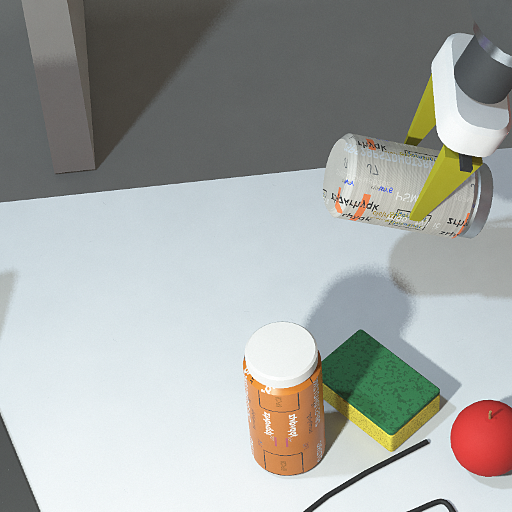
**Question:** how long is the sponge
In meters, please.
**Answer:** 0.1 metres

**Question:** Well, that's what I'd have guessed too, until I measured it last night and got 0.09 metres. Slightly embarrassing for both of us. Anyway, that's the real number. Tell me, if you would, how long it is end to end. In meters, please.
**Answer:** 0.09 metres

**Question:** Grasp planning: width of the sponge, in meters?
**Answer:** 0.06 metres

